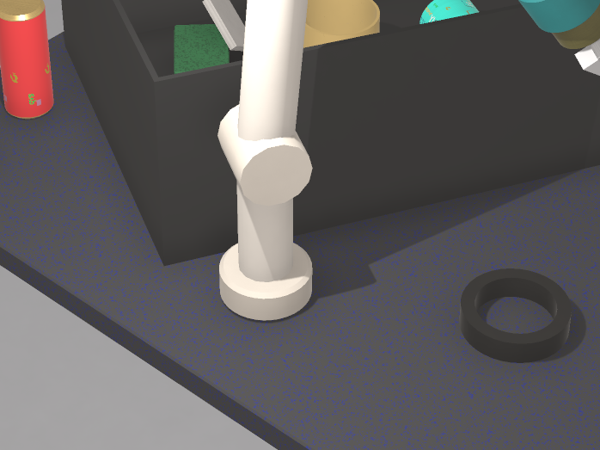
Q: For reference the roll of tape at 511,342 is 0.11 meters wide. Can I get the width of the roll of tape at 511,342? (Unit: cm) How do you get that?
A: True span ~ 11.0 cm (your figure)
Answer: 11.0 cm
